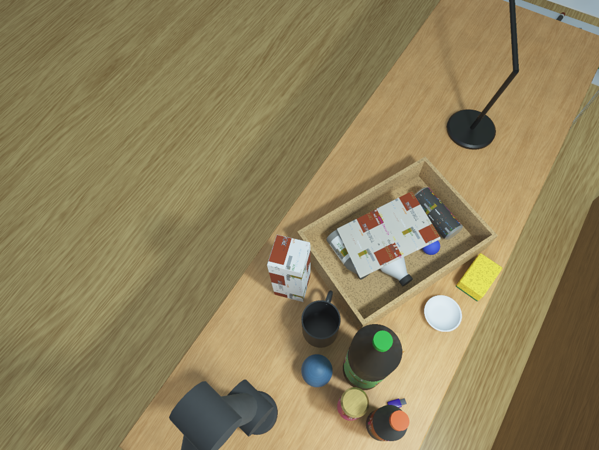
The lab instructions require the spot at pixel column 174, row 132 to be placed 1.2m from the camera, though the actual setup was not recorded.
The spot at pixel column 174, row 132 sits 2.168m from the camera.
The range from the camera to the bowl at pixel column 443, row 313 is 1.027m.
